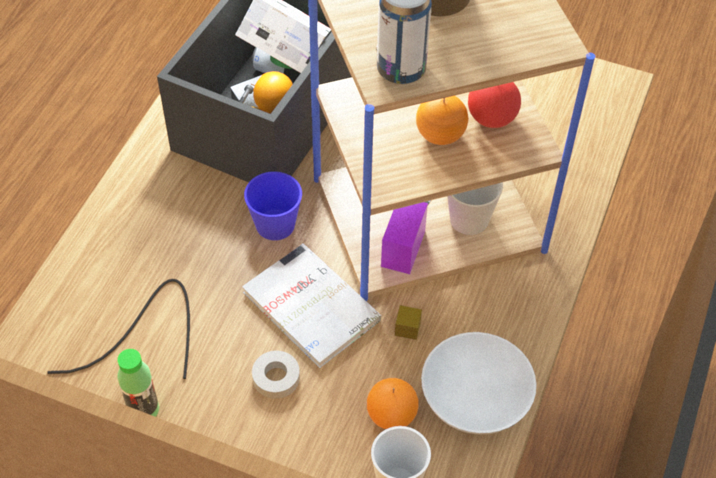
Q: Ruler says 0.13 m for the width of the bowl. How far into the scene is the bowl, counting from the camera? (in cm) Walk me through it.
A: Physical size = 13.0 cm, as given
Endpoints: (422, 383), (535, 383)
Size in the image = 535 - 422 = 113 px
Focal length ≈ 1170 px
Depth = focal length × physical size / size in the image = 1170 × 13.0 / 113 = 134.6 cm
